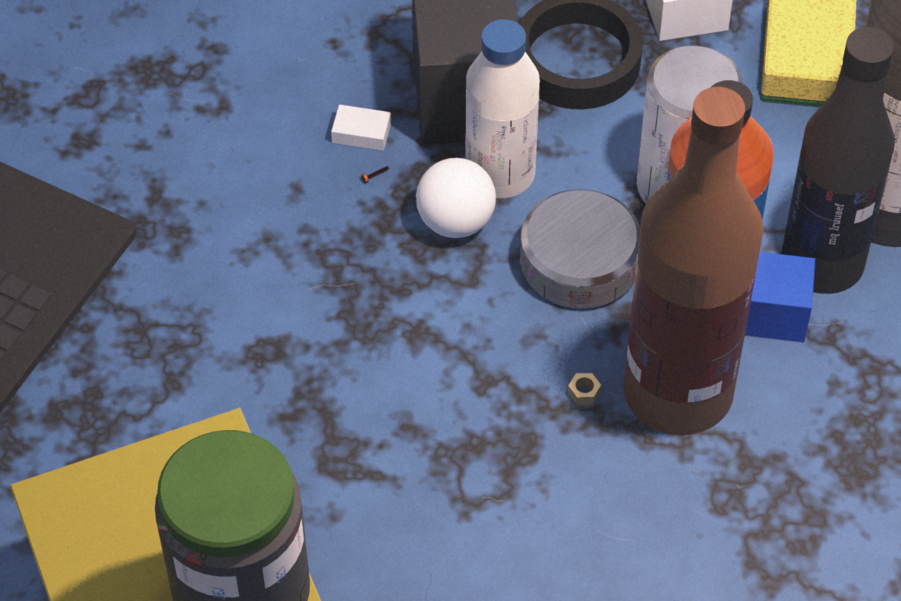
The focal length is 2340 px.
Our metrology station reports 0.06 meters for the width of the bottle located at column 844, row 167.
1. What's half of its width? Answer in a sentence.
That would be 0.03 meters.
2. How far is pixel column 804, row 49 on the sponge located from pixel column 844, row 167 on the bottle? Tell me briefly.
Straight line: 0.23 meters.
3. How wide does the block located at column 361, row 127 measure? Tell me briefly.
0.04 meters
